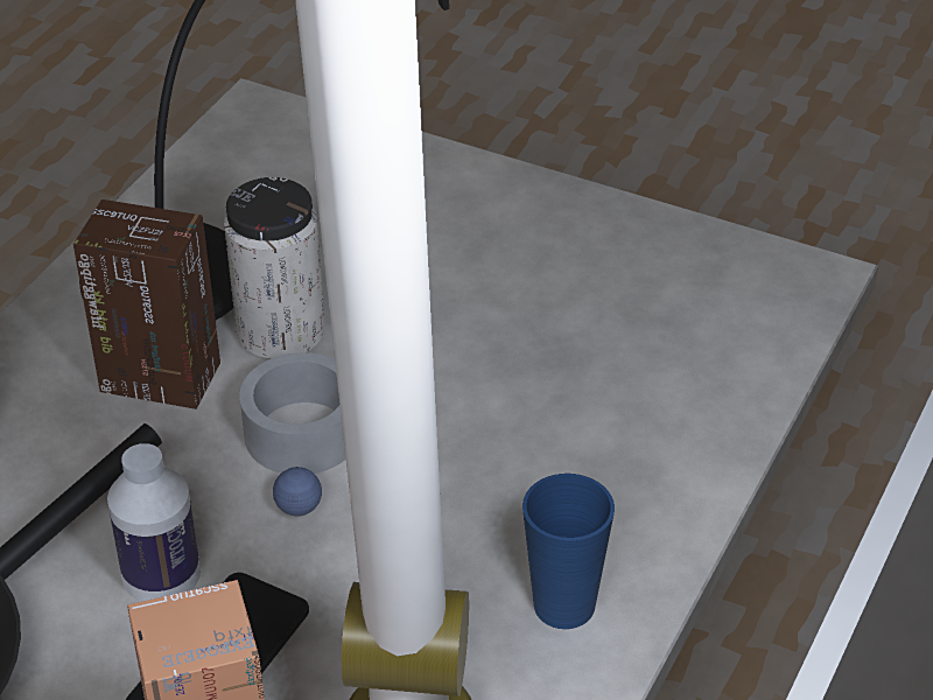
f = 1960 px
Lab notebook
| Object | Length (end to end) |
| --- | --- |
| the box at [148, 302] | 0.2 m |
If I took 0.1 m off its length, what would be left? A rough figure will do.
0.1 m
